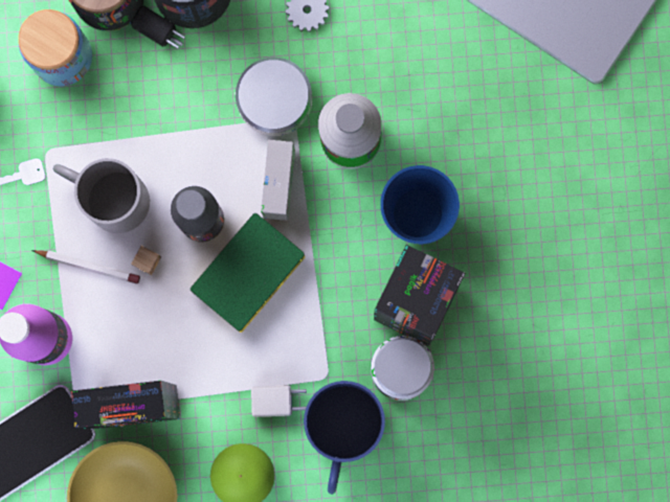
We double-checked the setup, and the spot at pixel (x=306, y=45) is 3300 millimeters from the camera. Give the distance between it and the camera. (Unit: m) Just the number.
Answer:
3.3
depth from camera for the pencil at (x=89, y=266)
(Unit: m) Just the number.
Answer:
3.26
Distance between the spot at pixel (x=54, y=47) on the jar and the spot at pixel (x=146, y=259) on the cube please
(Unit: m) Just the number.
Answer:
0.34
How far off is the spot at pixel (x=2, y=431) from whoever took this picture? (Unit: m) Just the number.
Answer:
3.24
